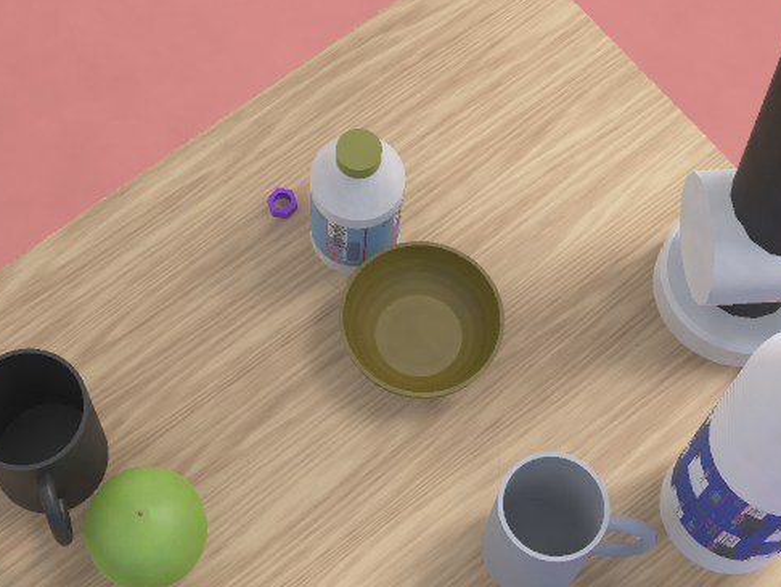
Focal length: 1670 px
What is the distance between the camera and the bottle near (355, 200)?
1090 millimetres
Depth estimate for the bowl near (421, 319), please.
1165 millimetres
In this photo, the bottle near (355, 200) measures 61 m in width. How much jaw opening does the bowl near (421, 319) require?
110 millimetres
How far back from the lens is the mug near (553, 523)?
1104 millimetres
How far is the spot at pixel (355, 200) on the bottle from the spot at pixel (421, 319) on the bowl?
123 millimetres
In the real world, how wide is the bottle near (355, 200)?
That 61 m doesn't fit this picture. I'd estimate 61 millimetres.
